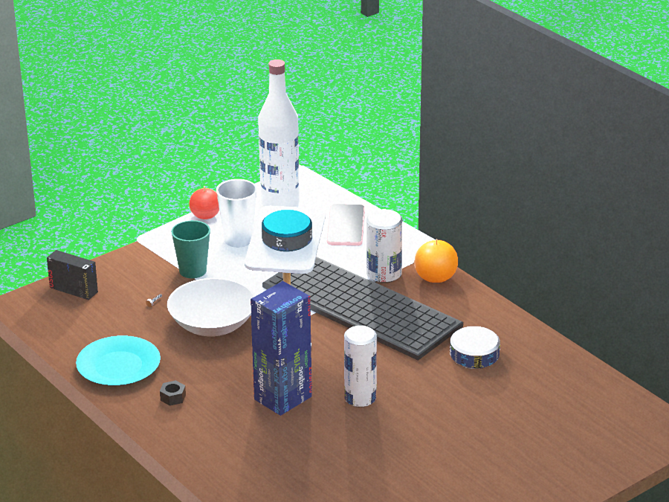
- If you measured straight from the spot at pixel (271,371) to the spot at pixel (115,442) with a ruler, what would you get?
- Approx. 0.61 m
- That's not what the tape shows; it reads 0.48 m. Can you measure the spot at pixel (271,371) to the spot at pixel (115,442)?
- 0.48 m
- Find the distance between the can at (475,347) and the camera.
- Approx. 2.53 m
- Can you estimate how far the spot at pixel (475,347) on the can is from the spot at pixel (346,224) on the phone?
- Approx. 0.39 m
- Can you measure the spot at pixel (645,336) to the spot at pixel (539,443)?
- Approx. 0.49 m
